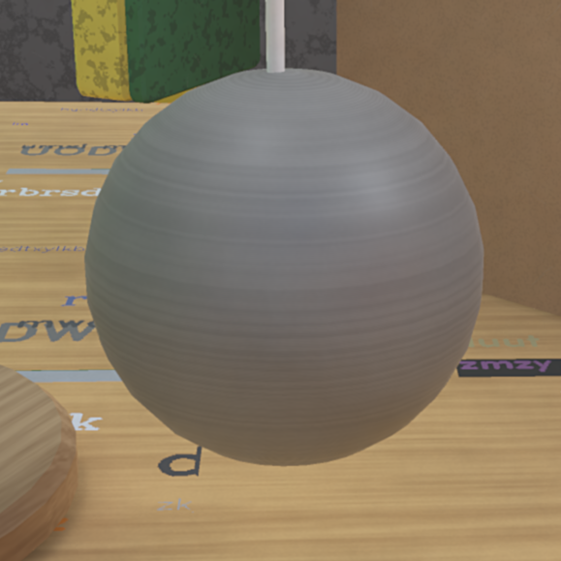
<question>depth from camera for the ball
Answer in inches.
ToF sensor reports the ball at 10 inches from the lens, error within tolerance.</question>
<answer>10 inches</answer>
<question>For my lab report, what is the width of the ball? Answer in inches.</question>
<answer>2.9 inches</answer>
